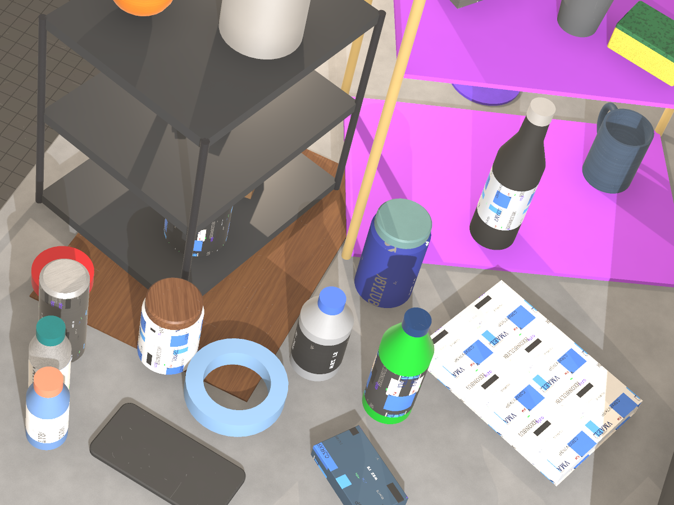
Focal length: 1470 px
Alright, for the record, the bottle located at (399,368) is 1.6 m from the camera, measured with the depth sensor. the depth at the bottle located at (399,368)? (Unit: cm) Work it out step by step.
Distance = 160.0 cm (your figure)
No estimate is needed, so the answer is 160.0 cm.
